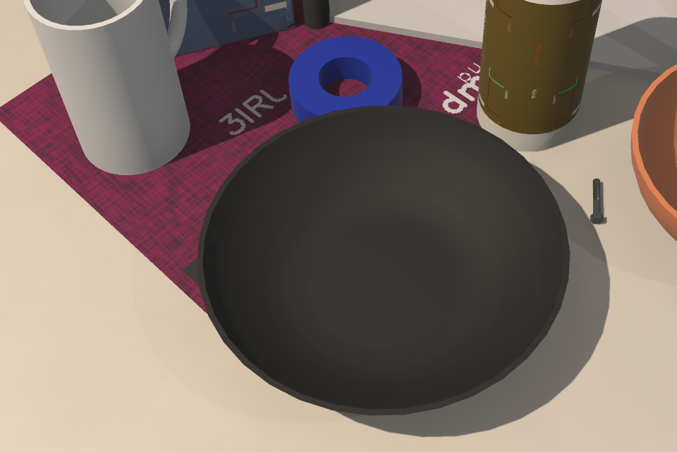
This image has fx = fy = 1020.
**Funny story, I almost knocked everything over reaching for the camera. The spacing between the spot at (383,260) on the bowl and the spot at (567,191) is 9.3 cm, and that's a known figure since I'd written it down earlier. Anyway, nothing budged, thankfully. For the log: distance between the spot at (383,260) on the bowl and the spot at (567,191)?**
9.3 cm

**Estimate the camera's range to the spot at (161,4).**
50 cm

